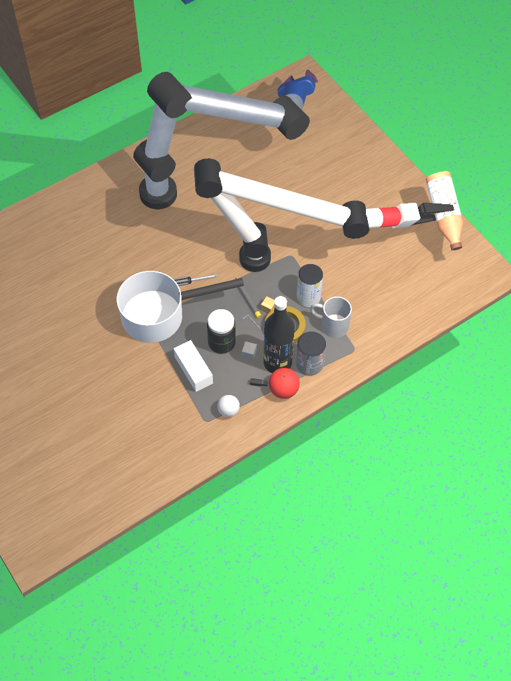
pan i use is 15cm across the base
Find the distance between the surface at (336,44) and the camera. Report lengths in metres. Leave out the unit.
4.68
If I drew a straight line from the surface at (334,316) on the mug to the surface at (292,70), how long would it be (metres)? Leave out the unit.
0.91
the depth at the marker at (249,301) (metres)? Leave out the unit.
2.93
